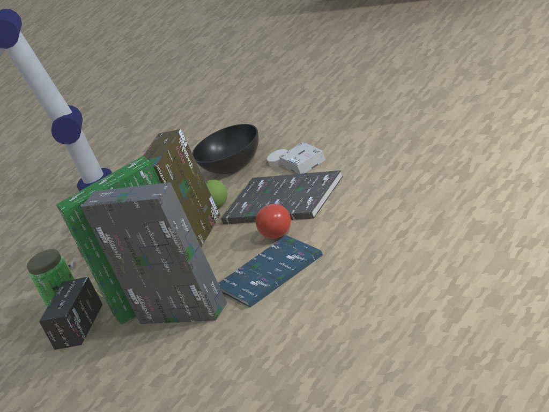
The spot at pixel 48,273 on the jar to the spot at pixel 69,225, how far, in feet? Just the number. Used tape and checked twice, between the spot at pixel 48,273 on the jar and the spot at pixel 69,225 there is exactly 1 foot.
1
